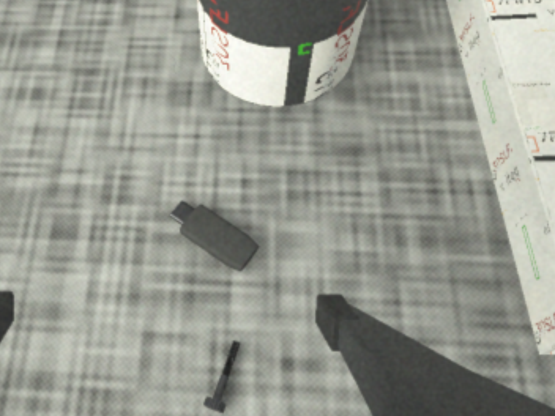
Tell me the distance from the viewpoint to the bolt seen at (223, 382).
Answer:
Approximately 20.8 cm.
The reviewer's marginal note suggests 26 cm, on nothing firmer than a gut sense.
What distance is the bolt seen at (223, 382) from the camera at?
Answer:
Roughly 20.8 cm.
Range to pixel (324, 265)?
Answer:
It's roughly 23.2 cm from the lens.
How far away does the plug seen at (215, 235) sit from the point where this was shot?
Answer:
Approximately 22.8 cm.
